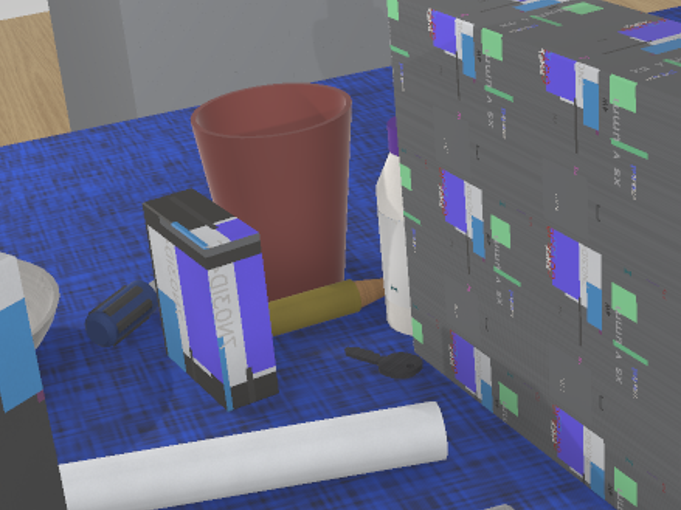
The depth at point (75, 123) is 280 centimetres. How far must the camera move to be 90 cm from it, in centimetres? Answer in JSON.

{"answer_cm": 190}

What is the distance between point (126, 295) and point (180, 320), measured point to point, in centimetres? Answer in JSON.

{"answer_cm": 7.5}

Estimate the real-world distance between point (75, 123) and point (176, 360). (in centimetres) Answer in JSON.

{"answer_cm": 206.4}

